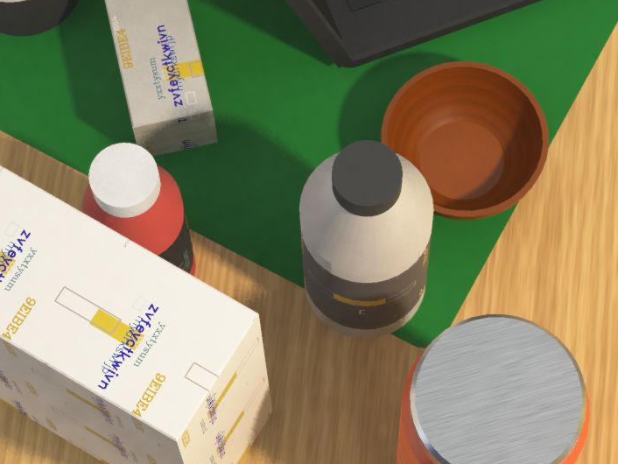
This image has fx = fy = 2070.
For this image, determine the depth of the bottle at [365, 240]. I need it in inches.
about 35.2in
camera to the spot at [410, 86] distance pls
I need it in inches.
about 39.7in
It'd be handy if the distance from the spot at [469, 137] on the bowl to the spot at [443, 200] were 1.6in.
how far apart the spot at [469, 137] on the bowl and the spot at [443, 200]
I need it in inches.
about 1.5in
